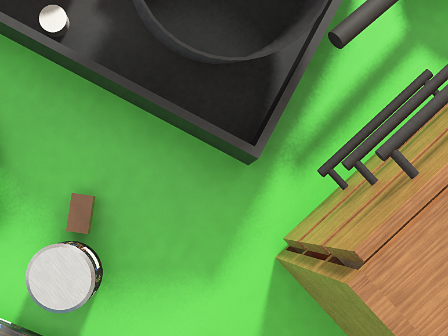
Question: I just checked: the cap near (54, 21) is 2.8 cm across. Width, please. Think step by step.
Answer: Actual span = 2.8 cm (given)
There's nothing to calculate: the width is 2.8 cm.
